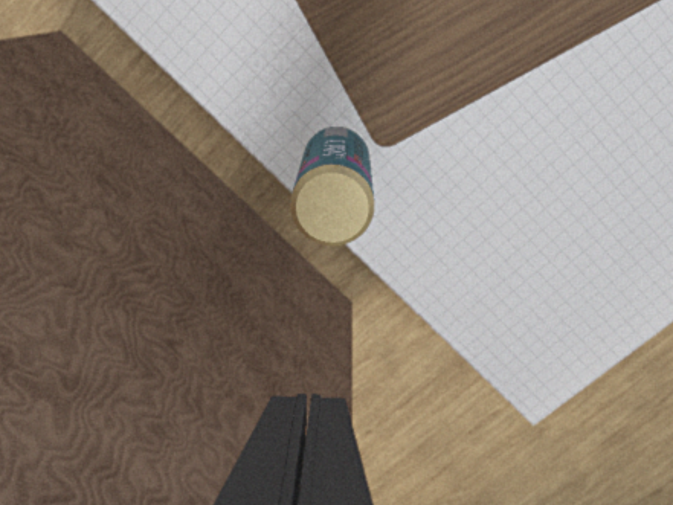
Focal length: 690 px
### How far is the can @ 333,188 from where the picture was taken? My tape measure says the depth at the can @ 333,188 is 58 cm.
The camera sees the can @ 333,188 at a depth of 58 cm.

